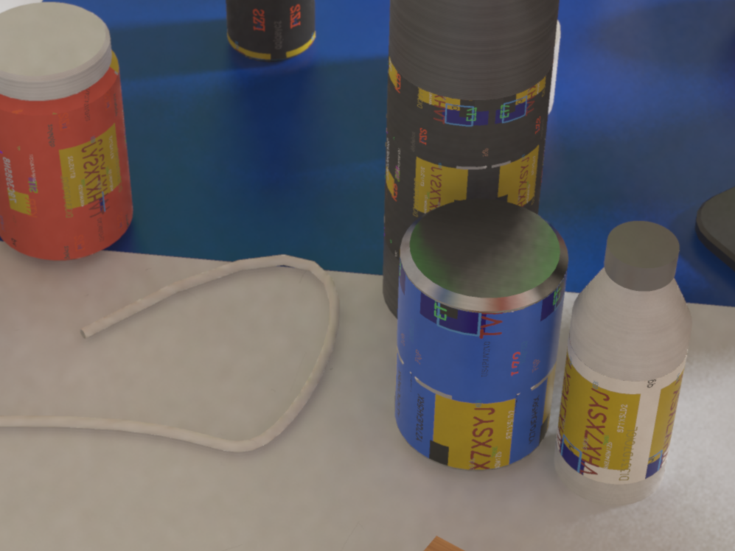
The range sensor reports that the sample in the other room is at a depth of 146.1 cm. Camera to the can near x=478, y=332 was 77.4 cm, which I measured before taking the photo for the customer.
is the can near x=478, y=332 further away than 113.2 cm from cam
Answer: no
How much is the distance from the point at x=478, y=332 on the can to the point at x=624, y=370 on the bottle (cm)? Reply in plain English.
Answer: A string stretched from the point at x=478, y=332 on the can to the point at x=624, y=370 on the bottle would measure 6.4 cm.
